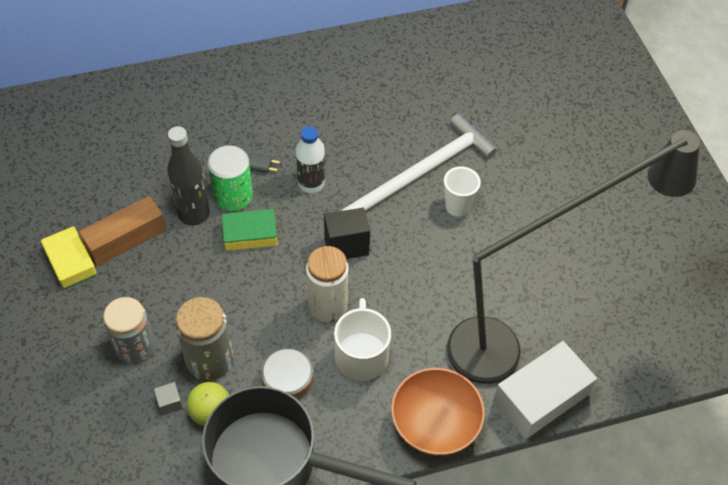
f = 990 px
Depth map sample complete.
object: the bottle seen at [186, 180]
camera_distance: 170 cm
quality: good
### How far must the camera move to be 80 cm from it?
90 cm

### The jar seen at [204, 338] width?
~8 cm

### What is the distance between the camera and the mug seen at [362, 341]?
~169 cm

